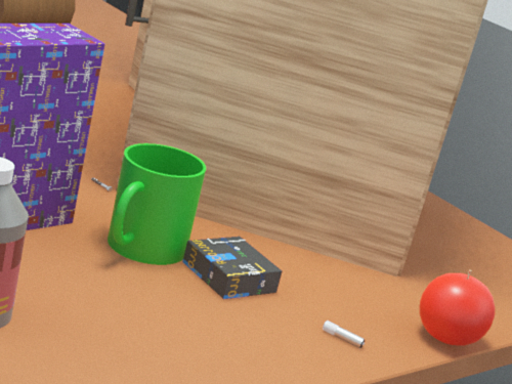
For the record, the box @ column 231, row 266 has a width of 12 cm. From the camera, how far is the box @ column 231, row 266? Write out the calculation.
Physical size ≈ 12.0 cm (as stated)
Edges: (198, 240), (263, 293)
Size in pixels = √((263 − 198)² + (293 − 240)²) = 84 px
Focal length ≈ 1140 px
Depth = focal length × physical size / size in pixels = 1140 × 12.0 / 84 = 162.9 cm
